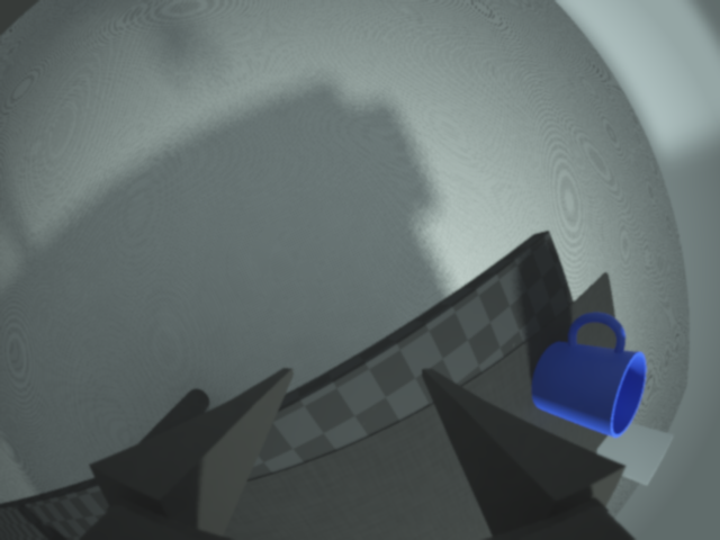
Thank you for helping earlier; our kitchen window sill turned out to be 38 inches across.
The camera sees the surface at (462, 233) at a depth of 44.7 inches.
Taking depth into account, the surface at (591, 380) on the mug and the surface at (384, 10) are 75.3 inches apart.
